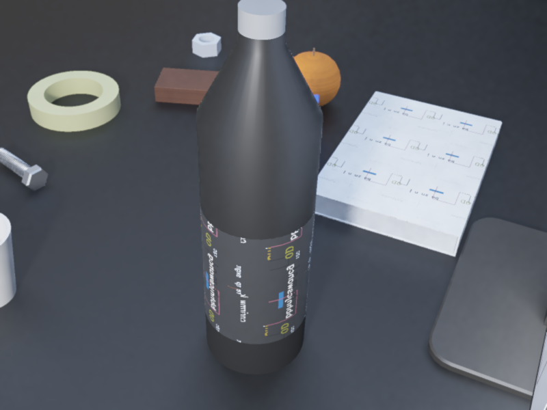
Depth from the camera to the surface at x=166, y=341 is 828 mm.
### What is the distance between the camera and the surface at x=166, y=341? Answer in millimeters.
828

